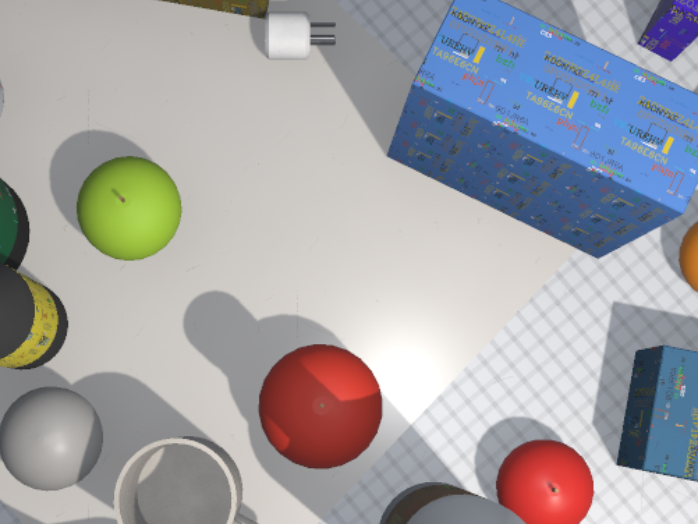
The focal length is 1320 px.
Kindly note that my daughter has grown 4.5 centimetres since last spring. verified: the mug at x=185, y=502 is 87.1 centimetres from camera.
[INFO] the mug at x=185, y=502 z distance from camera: 87.1 centimetres
